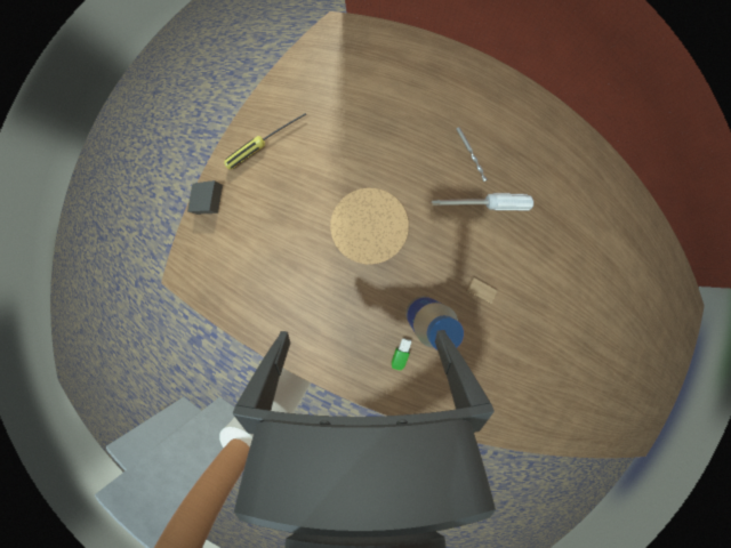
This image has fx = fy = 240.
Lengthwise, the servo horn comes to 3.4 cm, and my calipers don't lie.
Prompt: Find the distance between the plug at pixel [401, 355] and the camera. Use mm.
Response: 290

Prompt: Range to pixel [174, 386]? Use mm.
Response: 1297

